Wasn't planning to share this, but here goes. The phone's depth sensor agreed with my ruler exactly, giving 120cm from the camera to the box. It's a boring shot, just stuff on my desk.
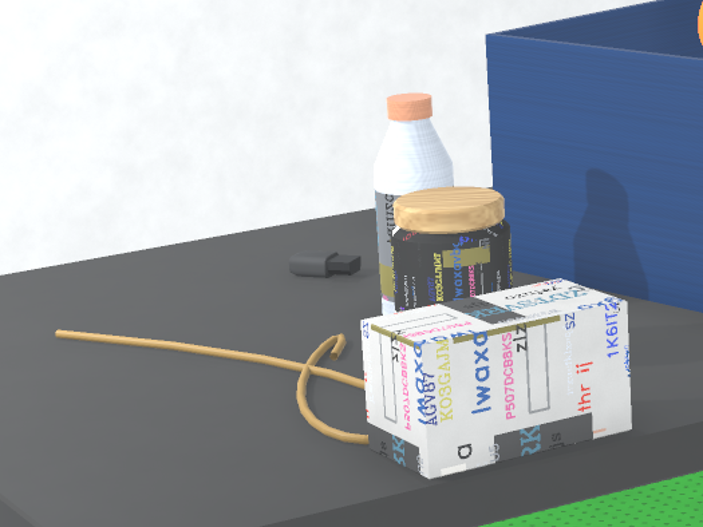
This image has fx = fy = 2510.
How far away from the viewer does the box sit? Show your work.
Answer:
Distance from the camera ≈ 120.0 cm (given)
There's nothing to calculate: the depth is 120.0 cm.
